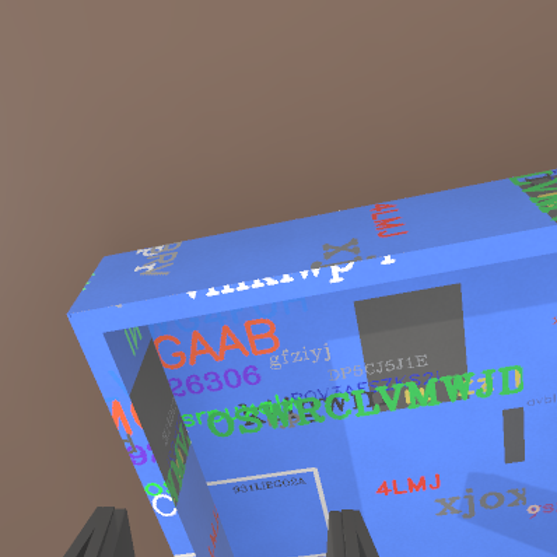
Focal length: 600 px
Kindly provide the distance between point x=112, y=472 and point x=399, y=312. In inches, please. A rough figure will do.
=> 4 inches
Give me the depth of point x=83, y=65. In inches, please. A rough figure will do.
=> 5 inches
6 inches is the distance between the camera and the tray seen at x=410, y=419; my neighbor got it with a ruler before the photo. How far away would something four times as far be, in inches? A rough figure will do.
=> 24 inches
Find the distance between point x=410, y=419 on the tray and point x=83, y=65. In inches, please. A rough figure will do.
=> 4 inches
